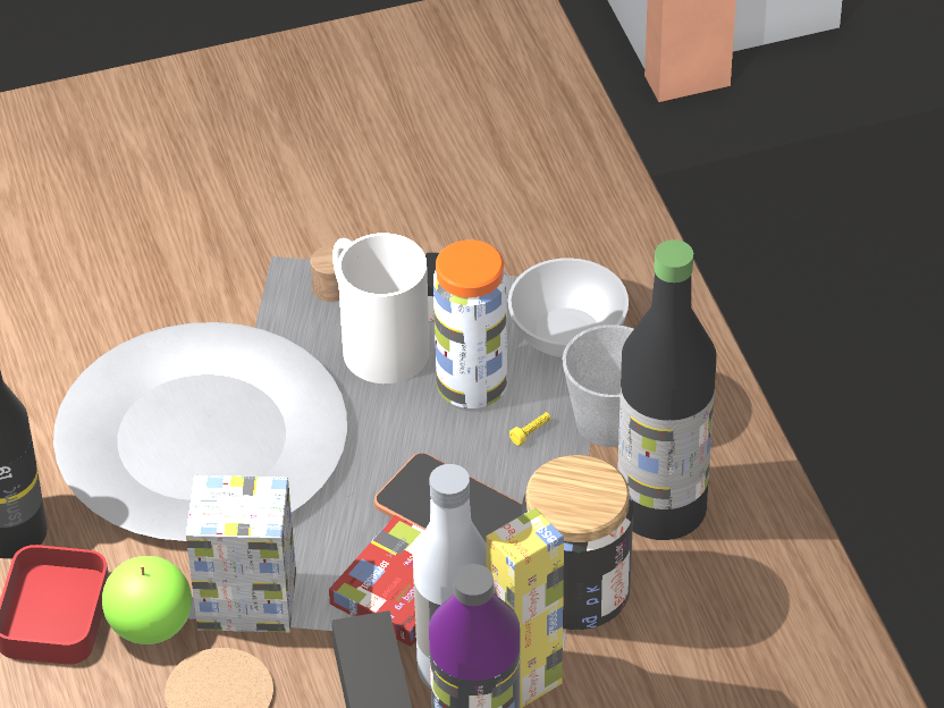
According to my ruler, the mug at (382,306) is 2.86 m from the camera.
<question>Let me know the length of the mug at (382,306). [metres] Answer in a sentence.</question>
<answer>The overall length of the mug at (382,306) works out to 0.14 m.</answer>
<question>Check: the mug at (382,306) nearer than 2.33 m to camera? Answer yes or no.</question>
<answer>no</answer>
